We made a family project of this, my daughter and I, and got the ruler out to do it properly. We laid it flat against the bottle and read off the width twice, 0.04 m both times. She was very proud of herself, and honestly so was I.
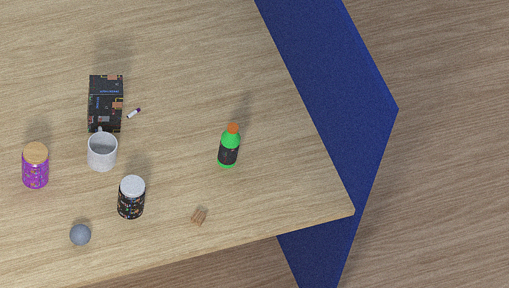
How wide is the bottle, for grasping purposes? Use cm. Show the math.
Actual size ≈ 4.0 cm (from the question)
There's nothing to calculate: the width is 4.0 cm.
